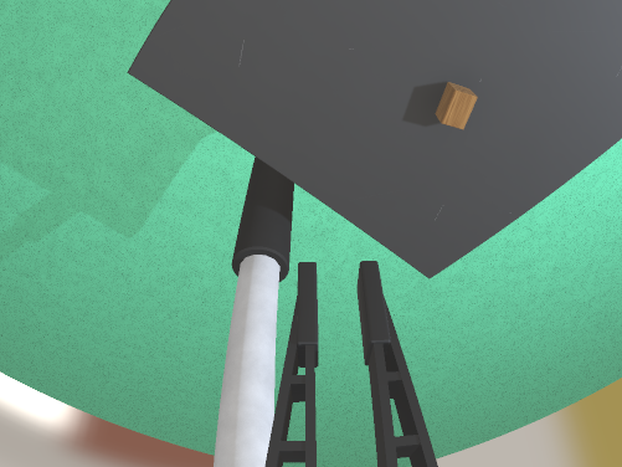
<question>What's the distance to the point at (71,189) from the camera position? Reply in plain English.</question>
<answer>The camera is 57.8 inches from the point at (71,189).</answer>
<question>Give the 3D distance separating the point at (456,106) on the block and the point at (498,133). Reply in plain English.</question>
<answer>It's about 3.7 inches.</answer>
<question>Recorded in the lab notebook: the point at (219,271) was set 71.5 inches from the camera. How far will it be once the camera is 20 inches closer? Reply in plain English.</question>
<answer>That would be 51.5 inches.</answer>
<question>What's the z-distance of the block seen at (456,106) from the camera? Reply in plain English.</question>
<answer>It's 15.5 inches away.</answer>
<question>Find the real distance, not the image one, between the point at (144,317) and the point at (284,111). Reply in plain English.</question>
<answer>Straight line: 79.8 inches.</answer>
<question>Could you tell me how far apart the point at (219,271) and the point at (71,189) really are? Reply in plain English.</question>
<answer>31.8 inches</answer>
